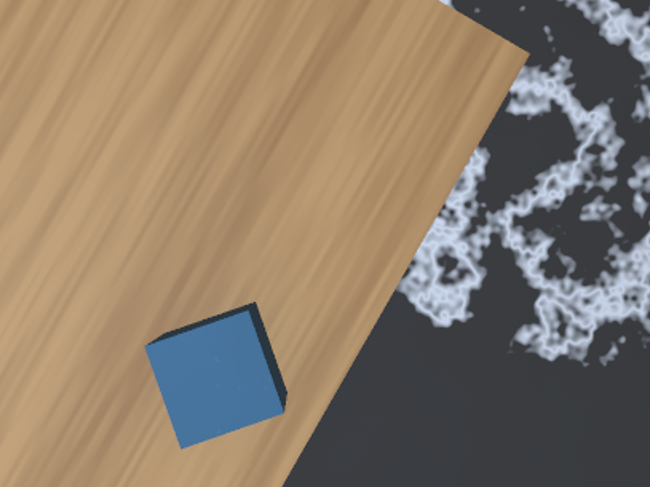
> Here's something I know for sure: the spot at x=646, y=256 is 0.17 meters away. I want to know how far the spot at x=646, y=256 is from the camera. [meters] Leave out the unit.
0.17
